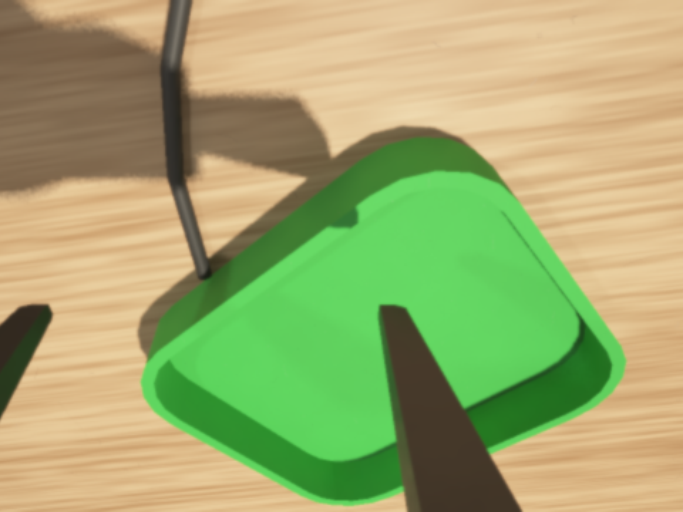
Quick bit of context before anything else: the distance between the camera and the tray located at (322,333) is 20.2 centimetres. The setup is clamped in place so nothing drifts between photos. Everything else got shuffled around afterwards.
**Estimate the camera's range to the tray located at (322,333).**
It's 20.2 centimetres, as stated.

